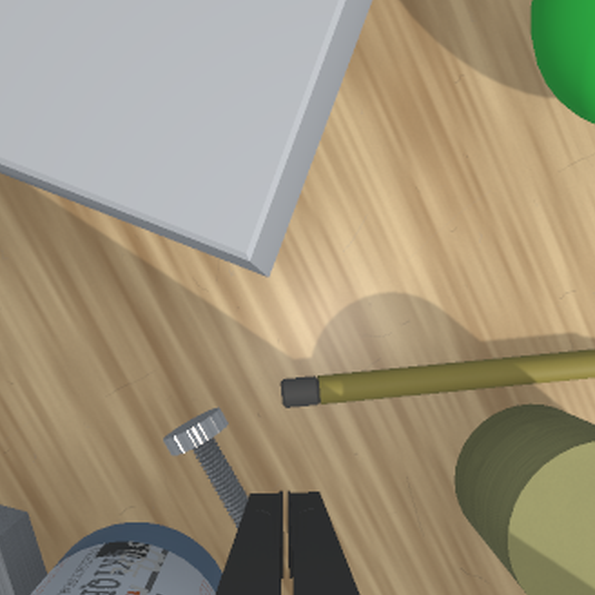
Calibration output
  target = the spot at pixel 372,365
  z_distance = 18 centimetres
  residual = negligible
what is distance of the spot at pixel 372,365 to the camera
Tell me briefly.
18 centimetres.
